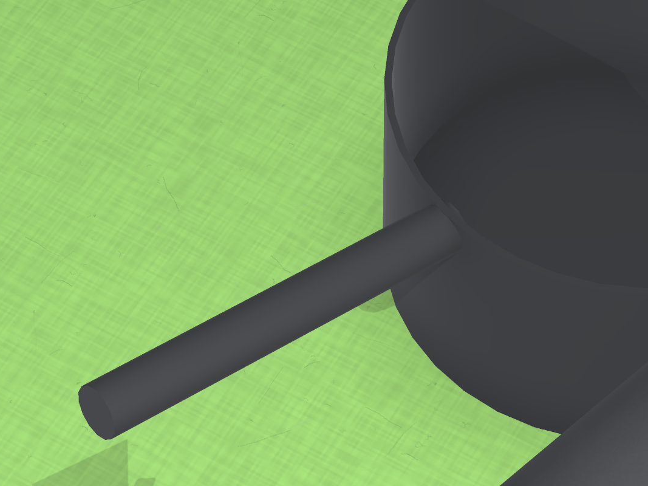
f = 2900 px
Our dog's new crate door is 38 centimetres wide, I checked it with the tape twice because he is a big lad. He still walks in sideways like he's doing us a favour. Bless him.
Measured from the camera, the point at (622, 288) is 110.5 centimetres away.
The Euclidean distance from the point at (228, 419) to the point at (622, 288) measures 19.1 centimetres.
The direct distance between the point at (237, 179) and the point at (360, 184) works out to 5.4 centimetres.
